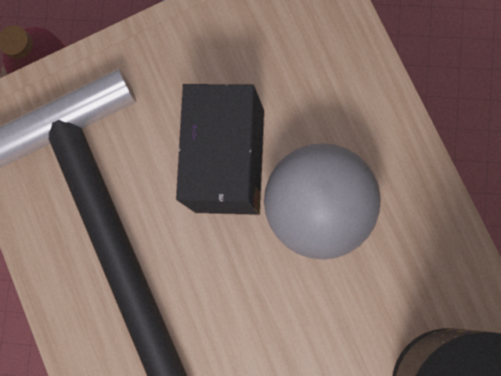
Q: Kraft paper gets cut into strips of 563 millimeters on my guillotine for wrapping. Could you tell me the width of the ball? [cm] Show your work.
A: Distance ≈ 50.0 cm
Edges: (281, 159), (363, 241)
Size in the image = sqrt((363 - 281)^2 + (241 - 159)^2) = 116 px
Focal length ≈ 800 px
Actual size = distance * size in the image / focal length = 50.0 * 116 / 800 = 7.2 cm
